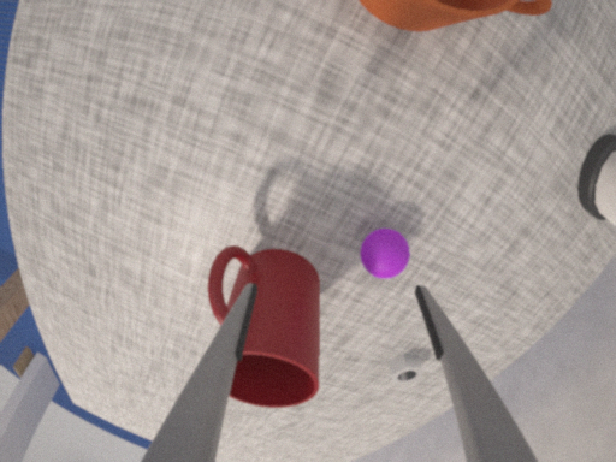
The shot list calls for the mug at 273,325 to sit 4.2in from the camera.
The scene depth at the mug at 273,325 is 7.1in.
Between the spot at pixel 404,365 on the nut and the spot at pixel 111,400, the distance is 24.3in.
